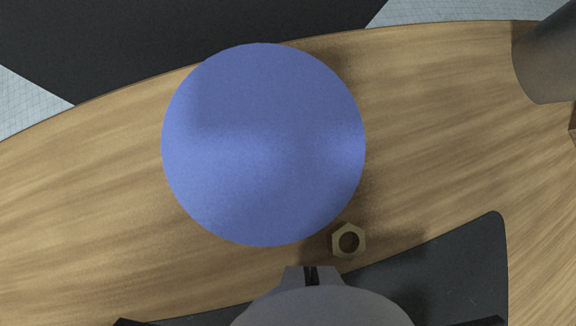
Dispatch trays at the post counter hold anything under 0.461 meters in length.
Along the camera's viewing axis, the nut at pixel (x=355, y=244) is 0.135 meters out.
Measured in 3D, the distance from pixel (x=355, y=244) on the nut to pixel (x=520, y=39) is 0.197 meters.
